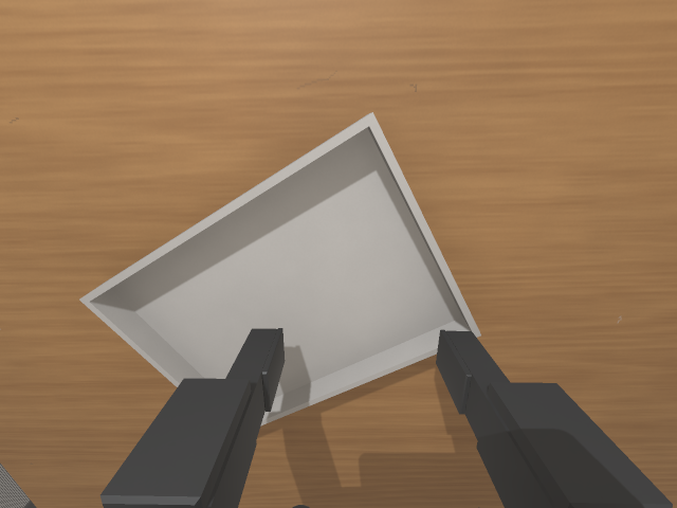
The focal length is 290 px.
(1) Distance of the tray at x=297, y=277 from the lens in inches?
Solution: 5.6
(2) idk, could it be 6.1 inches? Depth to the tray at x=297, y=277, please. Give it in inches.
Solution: 5.6
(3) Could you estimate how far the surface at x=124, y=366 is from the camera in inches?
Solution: 6.8
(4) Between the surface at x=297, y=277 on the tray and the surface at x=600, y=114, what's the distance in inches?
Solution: 5.6
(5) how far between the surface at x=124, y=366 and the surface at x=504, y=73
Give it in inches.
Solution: 9.4
